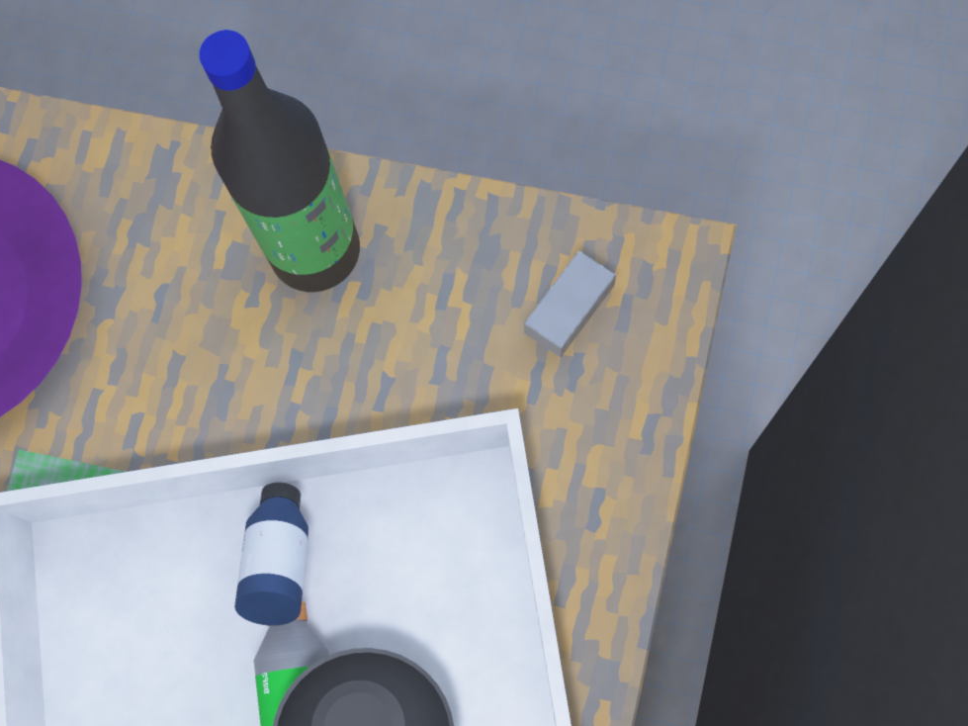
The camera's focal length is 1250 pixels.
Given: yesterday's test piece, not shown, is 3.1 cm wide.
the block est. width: 3.9 cm.
